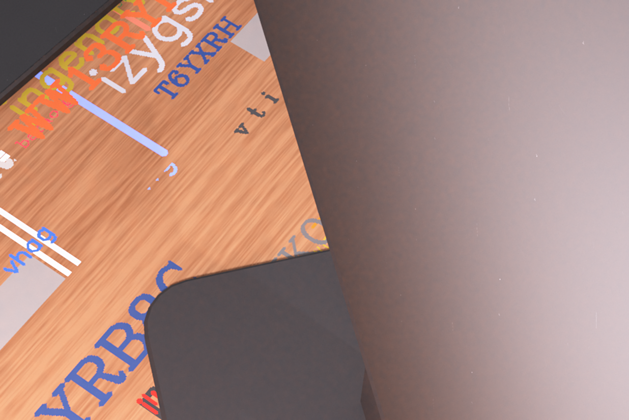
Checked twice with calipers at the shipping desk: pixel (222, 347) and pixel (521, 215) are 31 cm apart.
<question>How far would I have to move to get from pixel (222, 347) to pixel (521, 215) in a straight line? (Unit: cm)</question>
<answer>31 cm</answer>
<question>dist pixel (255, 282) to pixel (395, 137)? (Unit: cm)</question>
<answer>Around 23 cm</answer>
